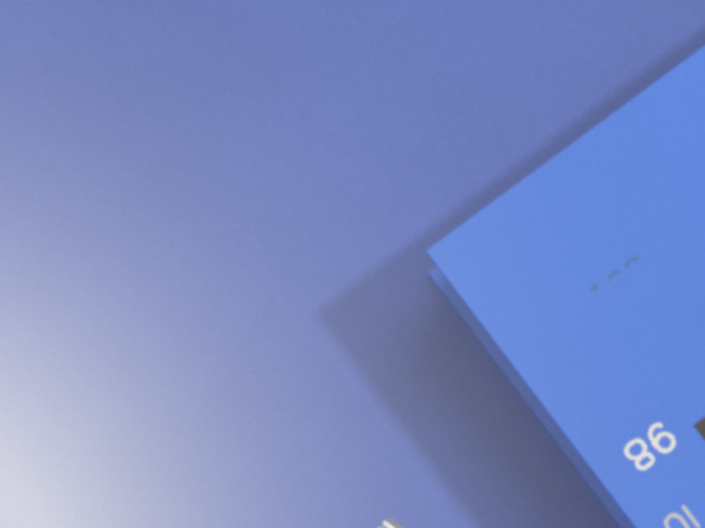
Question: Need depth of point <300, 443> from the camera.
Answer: around 33.2 in

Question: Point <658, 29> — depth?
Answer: around 33.5 in

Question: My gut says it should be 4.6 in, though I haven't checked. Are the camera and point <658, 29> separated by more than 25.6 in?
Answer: yes

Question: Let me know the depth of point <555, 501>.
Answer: around 33.1 in

